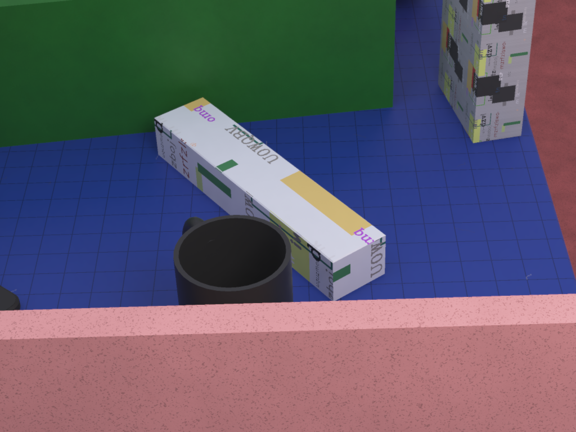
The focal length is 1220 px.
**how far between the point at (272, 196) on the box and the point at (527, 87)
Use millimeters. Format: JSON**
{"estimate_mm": 1897}

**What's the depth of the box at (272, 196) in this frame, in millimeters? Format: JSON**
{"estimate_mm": 823}

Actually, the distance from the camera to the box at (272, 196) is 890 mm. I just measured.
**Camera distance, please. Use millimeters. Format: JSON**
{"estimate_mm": 890}

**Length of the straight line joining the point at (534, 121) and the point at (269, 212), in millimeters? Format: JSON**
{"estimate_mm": 1948}

